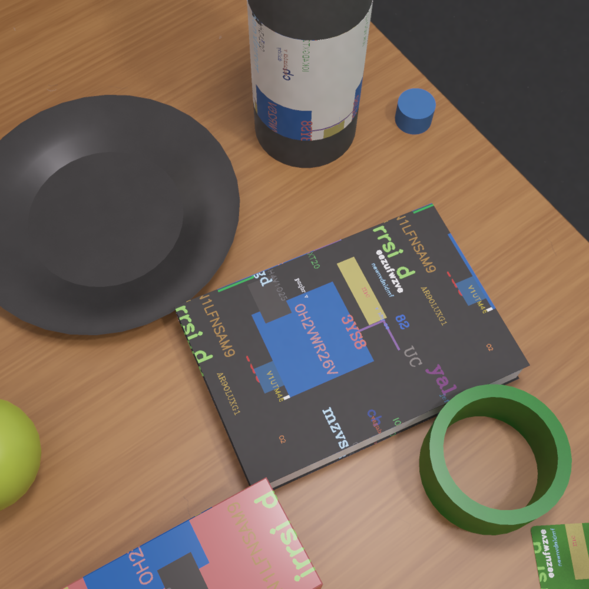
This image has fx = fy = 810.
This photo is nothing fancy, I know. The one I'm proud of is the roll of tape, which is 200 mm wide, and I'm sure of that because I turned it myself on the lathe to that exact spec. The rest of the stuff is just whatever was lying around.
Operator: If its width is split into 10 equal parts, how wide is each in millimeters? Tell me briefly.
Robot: It works out to 20 millimeters.
